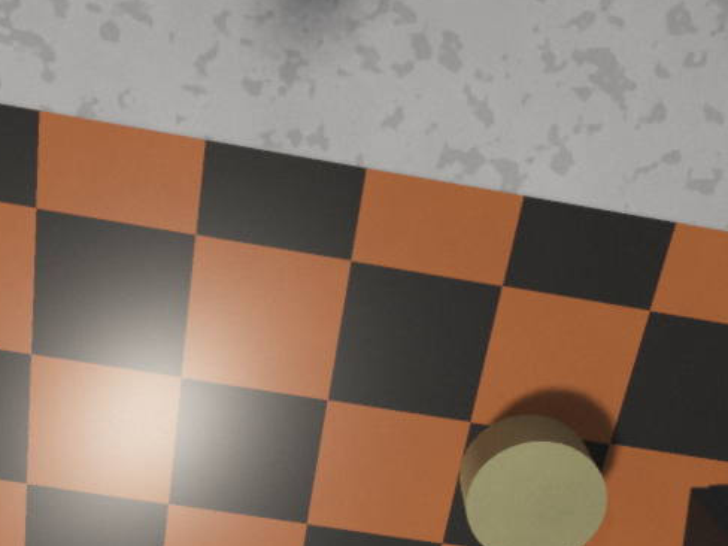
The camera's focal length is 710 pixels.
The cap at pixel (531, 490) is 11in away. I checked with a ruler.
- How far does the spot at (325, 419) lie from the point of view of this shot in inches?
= 11.7
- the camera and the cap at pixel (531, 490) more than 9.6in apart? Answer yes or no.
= Yes.
